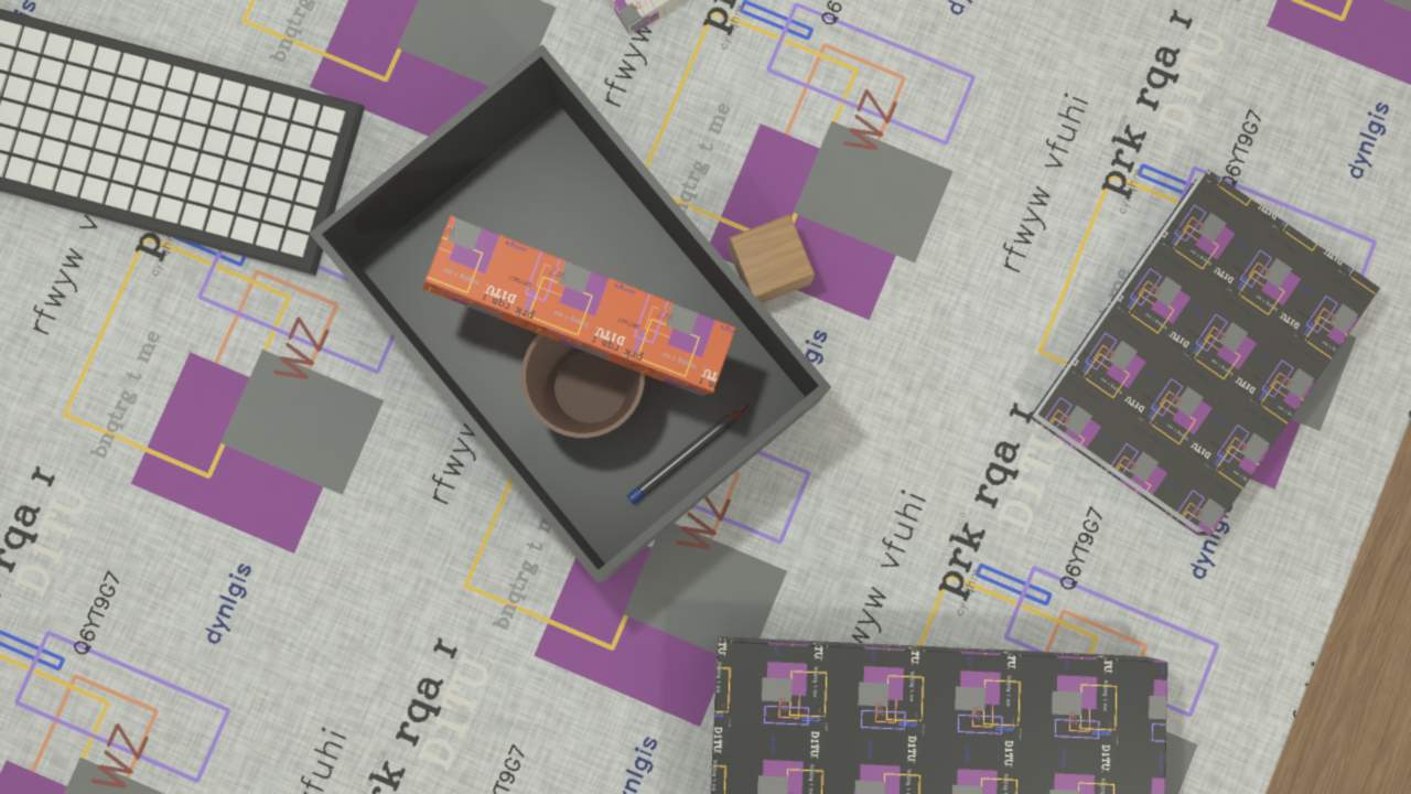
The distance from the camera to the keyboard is 1.216 meters.
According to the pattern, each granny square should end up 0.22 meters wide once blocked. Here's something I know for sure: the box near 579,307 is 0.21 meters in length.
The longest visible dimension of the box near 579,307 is 0.21 meters.
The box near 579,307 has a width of 0.053 meters.
